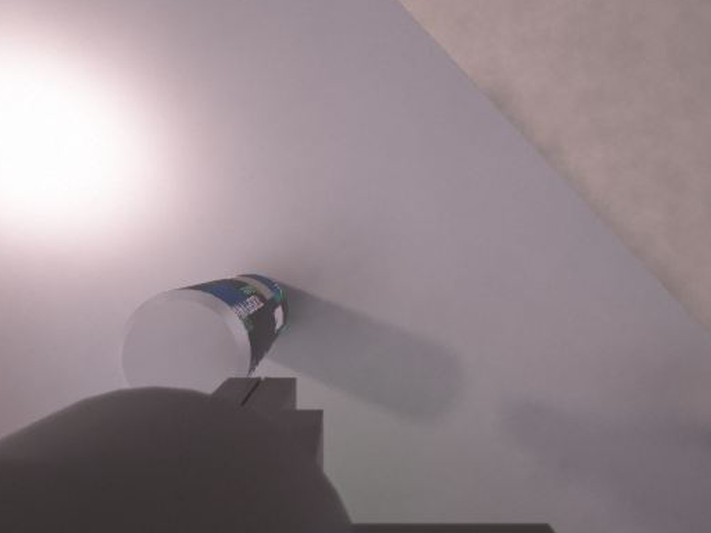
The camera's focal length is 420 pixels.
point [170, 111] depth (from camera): 29 centimetres
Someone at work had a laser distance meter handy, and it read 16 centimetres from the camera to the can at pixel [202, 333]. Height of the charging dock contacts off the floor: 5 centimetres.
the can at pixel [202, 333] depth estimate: 16 centimetres
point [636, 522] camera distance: 31 centimetres
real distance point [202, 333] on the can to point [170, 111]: 19 centimetres
